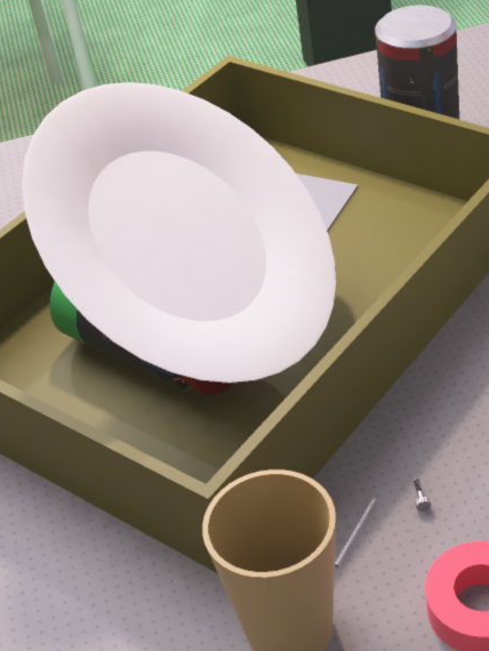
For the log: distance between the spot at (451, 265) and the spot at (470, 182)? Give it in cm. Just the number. 13.4
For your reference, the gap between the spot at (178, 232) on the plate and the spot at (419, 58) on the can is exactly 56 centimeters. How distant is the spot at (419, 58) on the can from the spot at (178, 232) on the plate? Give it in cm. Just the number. 56
